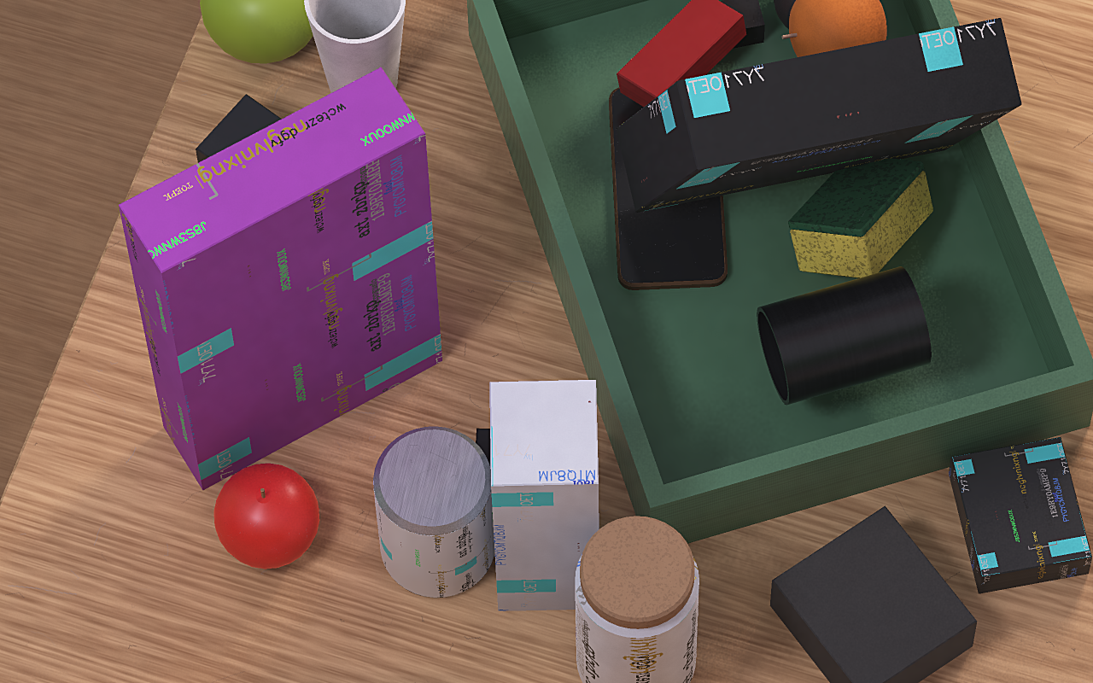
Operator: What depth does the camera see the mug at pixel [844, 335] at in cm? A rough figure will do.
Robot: 306
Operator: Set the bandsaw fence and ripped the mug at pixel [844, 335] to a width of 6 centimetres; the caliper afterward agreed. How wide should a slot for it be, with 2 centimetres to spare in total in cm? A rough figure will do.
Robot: 8
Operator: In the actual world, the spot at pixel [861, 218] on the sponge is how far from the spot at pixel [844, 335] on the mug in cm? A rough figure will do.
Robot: 9
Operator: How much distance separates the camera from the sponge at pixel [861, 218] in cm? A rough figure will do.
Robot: 289
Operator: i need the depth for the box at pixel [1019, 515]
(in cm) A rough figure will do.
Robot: 286
